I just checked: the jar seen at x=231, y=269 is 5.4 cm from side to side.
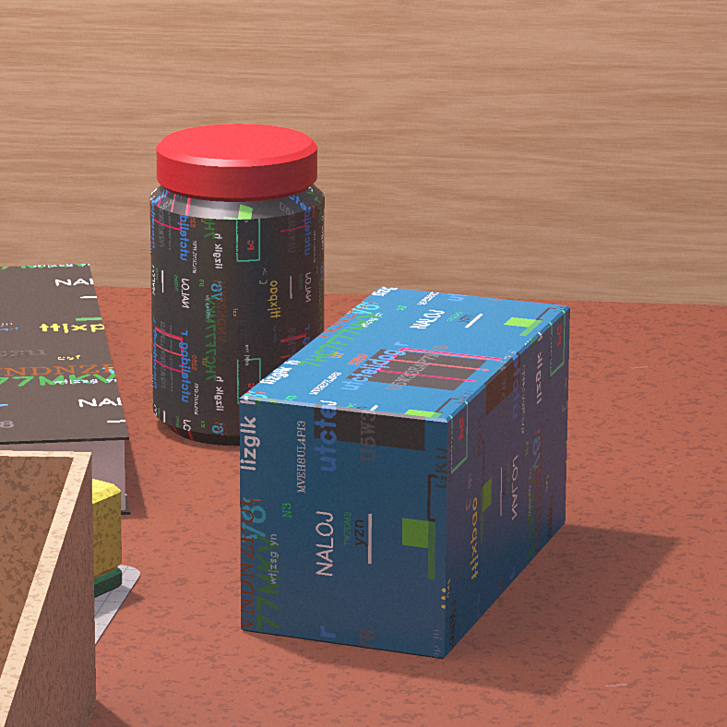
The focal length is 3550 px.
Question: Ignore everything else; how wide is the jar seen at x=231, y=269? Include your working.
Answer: Actual size = 5.4 cm (given)
So the width is 5.4 cm.
